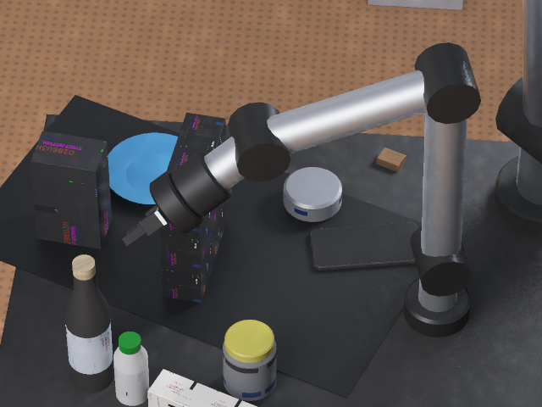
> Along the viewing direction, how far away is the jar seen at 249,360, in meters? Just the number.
3.39
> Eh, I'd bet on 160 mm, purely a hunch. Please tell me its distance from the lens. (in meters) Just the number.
3.39
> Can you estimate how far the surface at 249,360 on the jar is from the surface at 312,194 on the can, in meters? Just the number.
0.37
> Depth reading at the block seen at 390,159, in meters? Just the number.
3.75
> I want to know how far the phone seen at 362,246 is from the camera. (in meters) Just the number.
3.64
